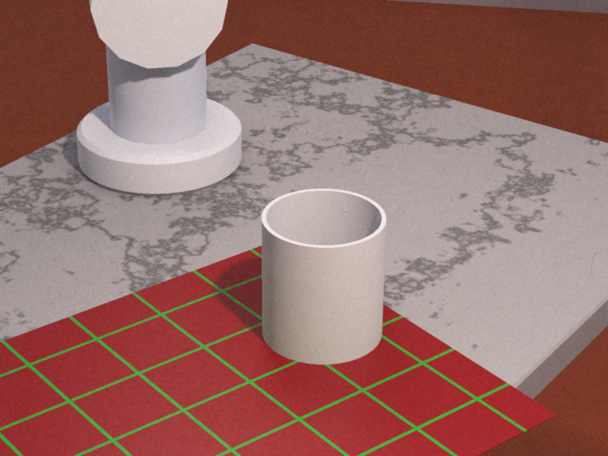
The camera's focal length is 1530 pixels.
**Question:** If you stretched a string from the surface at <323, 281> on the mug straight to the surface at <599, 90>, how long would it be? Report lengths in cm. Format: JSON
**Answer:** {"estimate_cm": 285.2}

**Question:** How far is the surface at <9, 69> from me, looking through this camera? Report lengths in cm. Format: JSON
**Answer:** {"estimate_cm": 383.4}

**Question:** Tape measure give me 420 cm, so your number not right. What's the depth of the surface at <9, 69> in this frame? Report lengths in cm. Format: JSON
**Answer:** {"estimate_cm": 420}

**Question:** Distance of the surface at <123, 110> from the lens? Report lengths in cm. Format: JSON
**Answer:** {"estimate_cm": 138.9}

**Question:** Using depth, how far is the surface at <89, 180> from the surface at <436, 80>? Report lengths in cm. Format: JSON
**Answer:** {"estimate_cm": 282.7}

